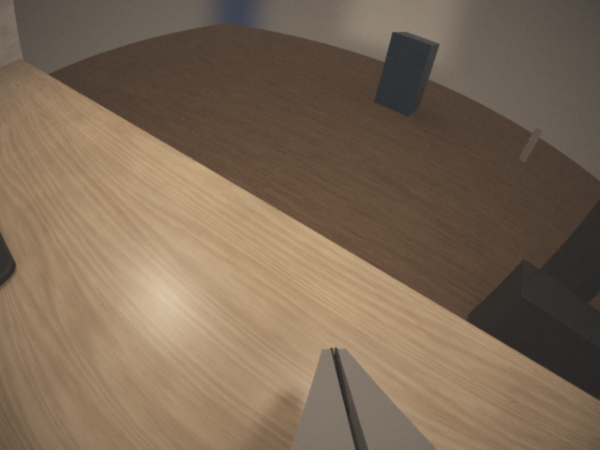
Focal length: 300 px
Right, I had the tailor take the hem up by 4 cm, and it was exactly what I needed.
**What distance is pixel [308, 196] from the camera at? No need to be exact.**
about 148 cm

